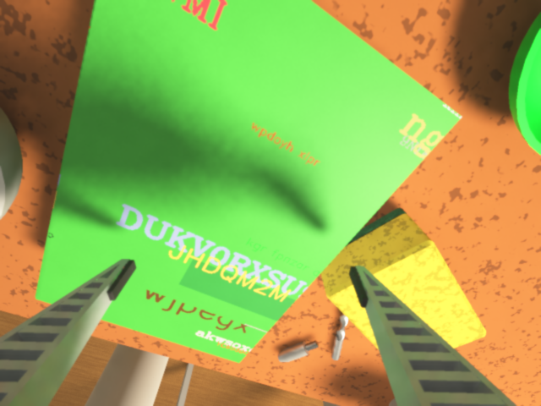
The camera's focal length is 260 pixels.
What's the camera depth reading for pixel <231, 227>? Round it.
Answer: The camera is separated from pixel <231, 227> by 12 cm.
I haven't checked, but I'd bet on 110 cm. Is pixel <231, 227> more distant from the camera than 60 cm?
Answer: Nope.
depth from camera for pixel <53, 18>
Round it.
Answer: The scene depth at pixel <53, 18> is 11 cm.
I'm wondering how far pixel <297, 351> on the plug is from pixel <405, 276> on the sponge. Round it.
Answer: The 3D distance between pixel <405, 276> on the sponge and pixel <297, 351> on the plug comes to 13 cm.
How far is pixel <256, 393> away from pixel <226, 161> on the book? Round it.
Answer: Pixel <226, 161> on the book and pixel <256, 393> are 208 cm apart.
